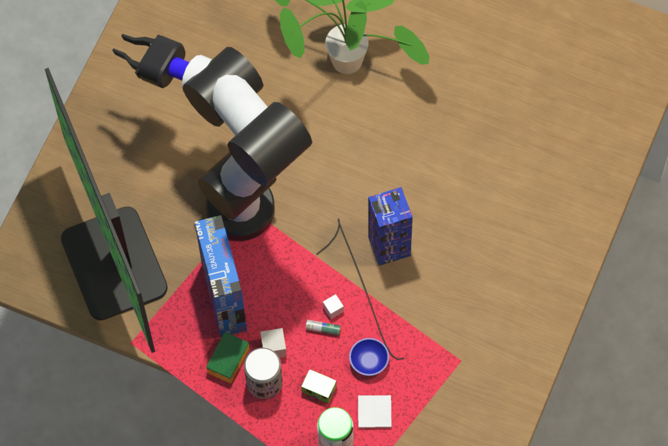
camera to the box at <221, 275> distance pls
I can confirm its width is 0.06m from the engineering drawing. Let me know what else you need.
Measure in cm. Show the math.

True span = 6.0 cm (from the question)
Edges: (206, 280), (236, 272)
Span in pixels = sqrt((236 - 206)**2 + (280 - 272)**2) = 31 px
Focal length ~ 2310 px
Distance from the camera = focal length * true span / span in pixels = 2310 * 6.0 / 31 = 447.1 cm
